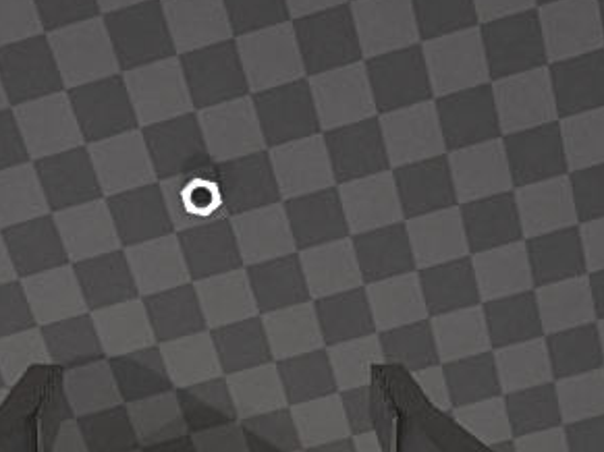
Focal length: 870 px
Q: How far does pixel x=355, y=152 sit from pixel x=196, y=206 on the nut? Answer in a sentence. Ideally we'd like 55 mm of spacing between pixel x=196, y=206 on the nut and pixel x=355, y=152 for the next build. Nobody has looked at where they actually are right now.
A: From pixel x=196, y=206 on the nut to pixel x=355, y=152 it is 62 mm.
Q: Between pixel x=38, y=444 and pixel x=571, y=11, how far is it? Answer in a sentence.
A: The segment joining pixel x=571, y=11 and pixel x=38, y=444 has a length of 244 mm.
